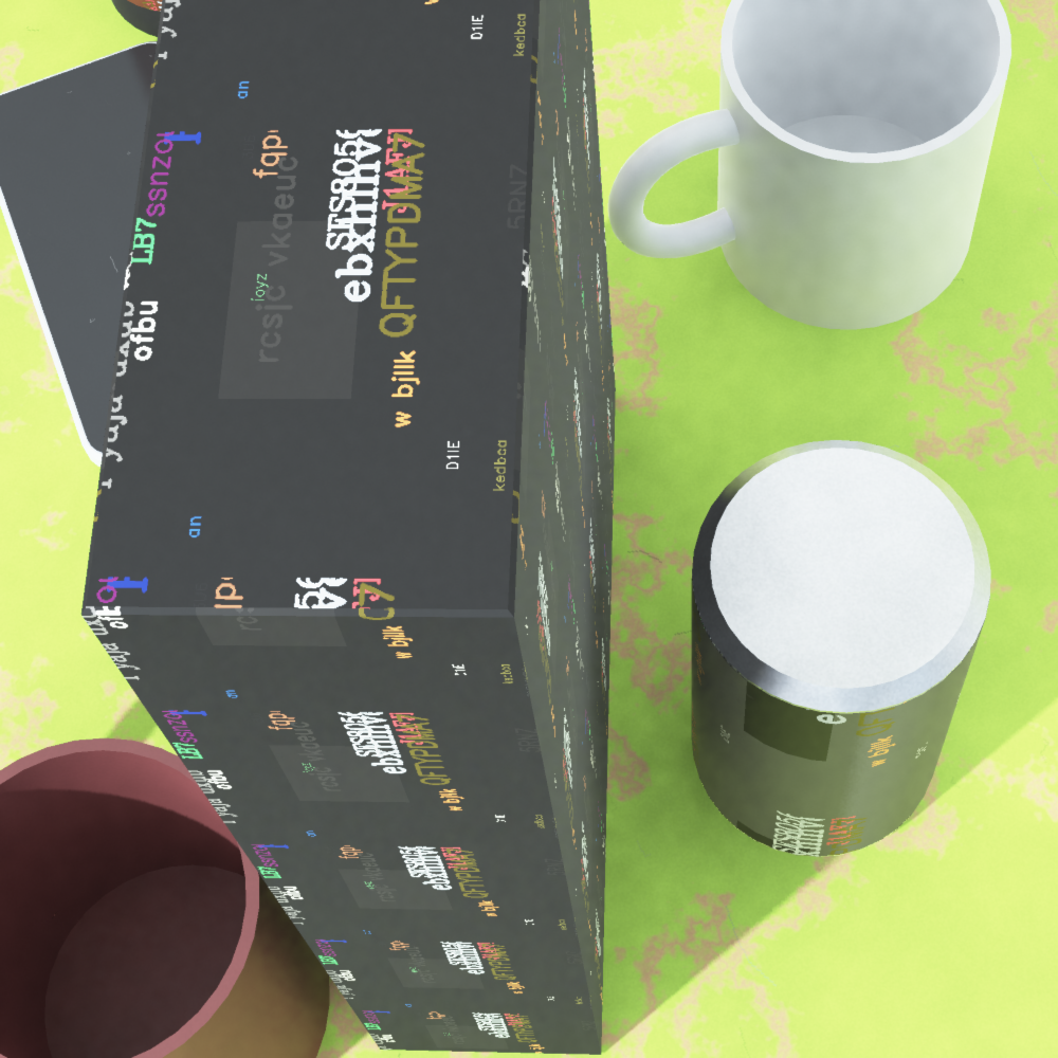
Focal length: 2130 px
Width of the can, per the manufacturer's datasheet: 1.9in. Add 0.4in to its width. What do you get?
2.3in
